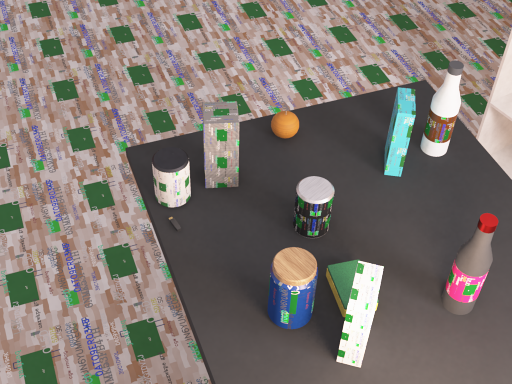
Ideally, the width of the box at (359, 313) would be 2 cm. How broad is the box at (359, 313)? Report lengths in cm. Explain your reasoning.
Distance from the camera: about 116.7 cm
Edge pixels: (347, 311), (373, 317)
Apparent span = sqrt((373 - 347)^2 + (317 - 311)^2) = 27 px
Focal length: about 730 px
Real span = distance from the camera * apparent span / focal length = 116.7 * 27 / 730 = 4.3 cm
